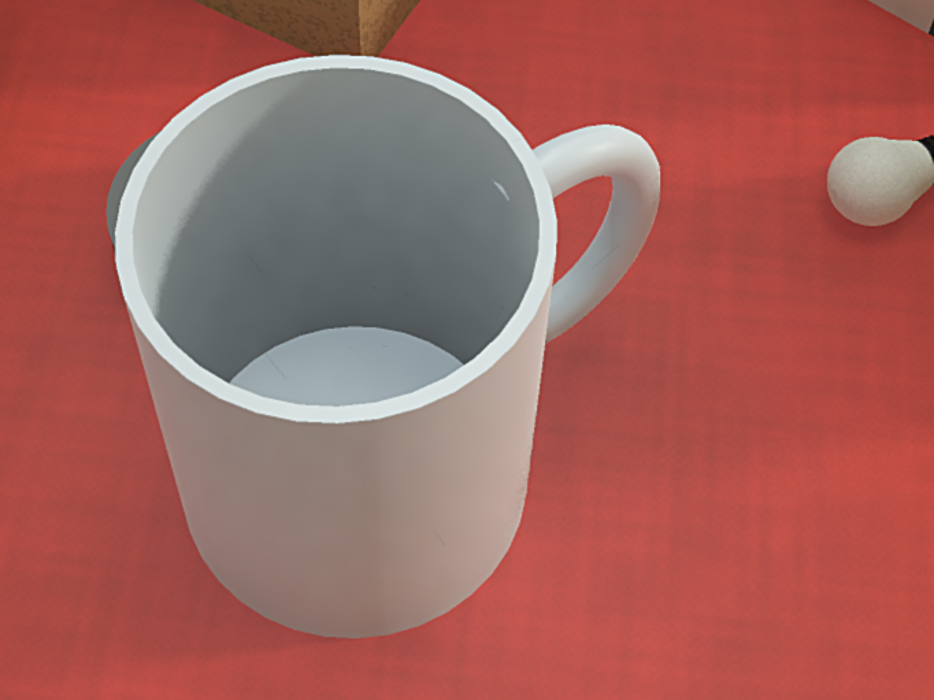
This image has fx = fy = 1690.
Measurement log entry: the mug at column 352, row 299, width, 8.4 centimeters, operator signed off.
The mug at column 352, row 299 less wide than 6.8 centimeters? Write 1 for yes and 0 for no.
0
